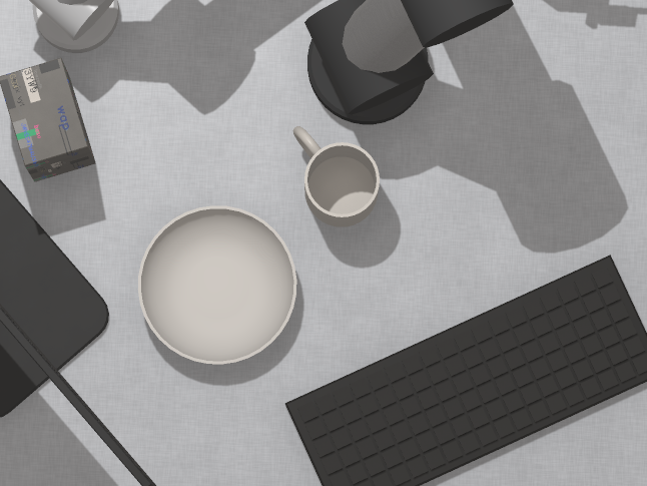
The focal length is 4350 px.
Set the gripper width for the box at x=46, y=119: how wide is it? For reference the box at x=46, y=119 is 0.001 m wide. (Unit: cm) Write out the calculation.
0.001 m can't be right, so I'll go by the picture.
Distance from the camera ~ 422.8 cm
Opposite edges: (14, 129), (79, 110)
Apparent size = sqrt((79 - 14)**2 + (129 - 110)**2) = 68 px
Actual size = distance from the camera * apparent size / focal length = 422.8 * 68 / 4350 = 6.6 cm
